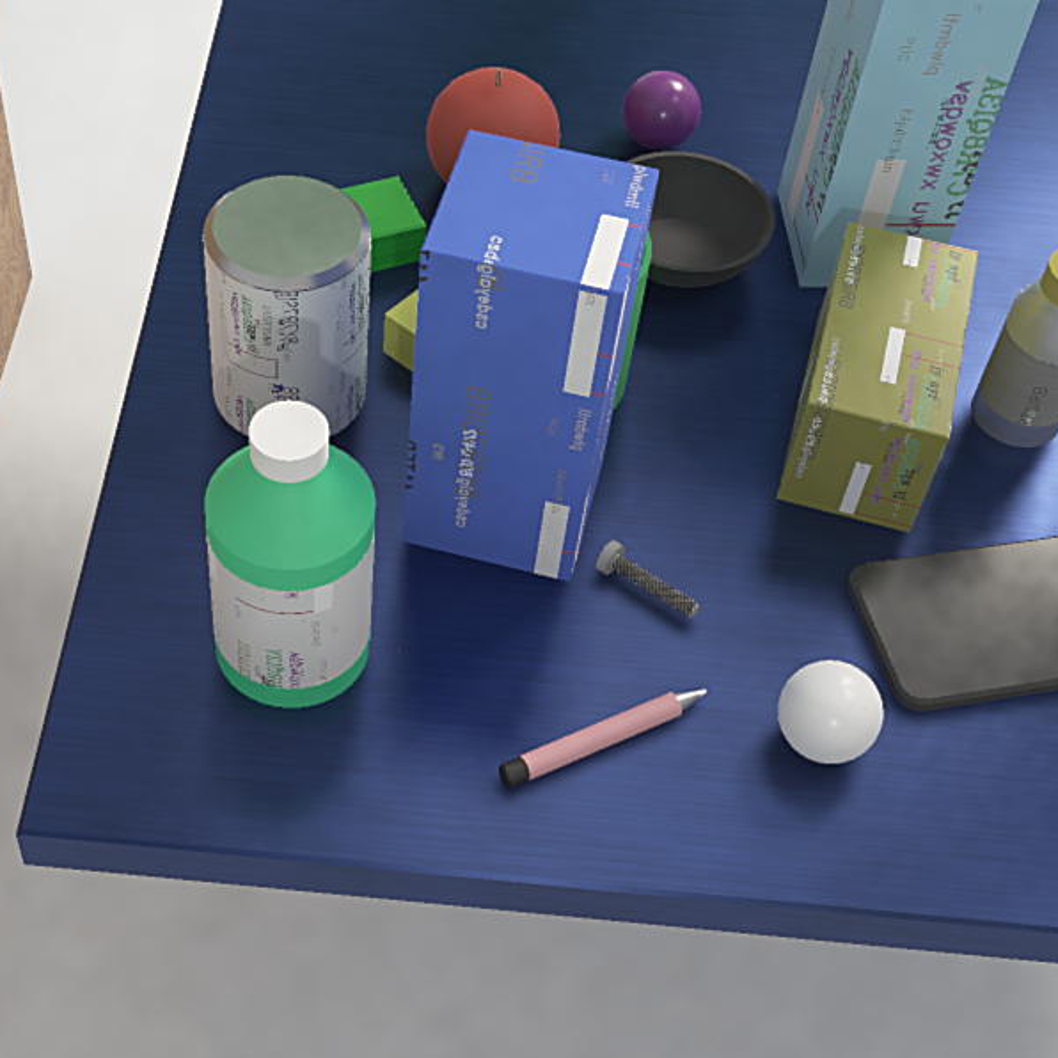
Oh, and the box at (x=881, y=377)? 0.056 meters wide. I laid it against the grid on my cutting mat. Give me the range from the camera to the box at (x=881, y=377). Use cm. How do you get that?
Actual span ≈ 5.6 cm, as given
Opposite edges: (808, 360), (955, 394)
Apparent span = √((955 - 808)² + (394 - 360)²) = 151 px
Focal length ≈ 1790 px
Depth = focal length · actual span / apparent span = 1790 · 5.6 / 151 = 66.4 cm
